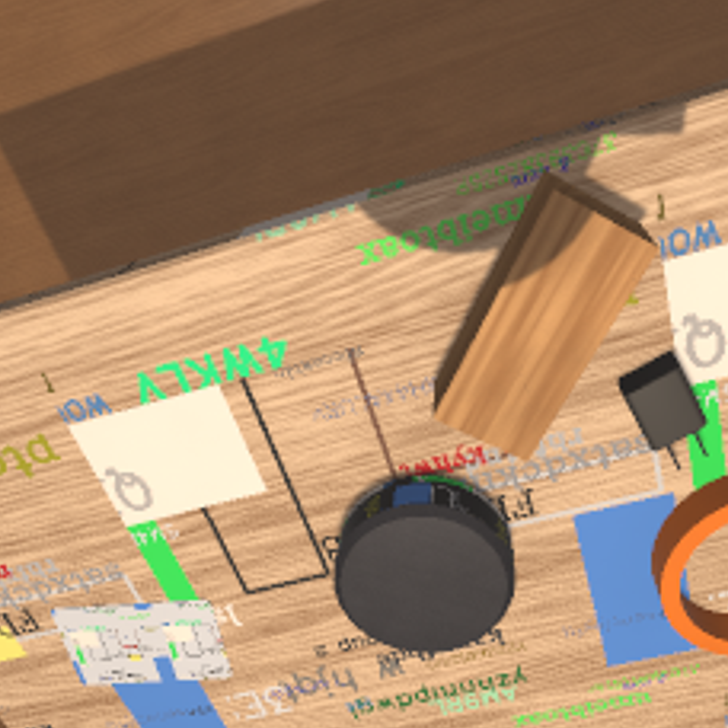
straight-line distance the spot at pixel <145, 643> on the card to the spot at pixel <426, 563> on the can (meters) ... 0.176
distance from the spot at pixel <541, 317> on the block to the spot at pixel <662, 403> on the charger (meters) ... 0.072
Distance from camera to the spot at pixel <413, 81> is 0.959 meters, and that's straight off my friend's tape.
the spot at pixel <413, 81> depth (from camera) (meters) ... 0.959
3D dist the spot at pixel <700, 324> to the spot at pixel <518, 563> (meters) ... 0.141
